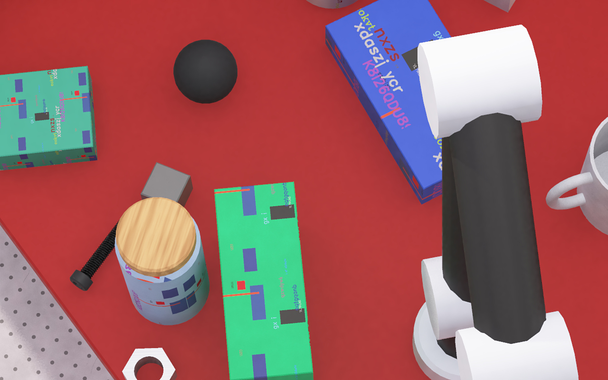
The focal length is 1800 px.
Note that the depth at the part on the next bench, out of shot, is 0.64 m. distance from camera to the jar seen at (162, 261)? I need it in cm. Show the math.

Actual span ≈ 6.7 cm
Edge pixels: (123, 274), (202, 247)
Span in the image = √((202 - 123)² + (274 - 247)²) = 83 px
Depth = focal length · actual span / span in the image = 1800 · 6.7 / 83 = 145.3 cm
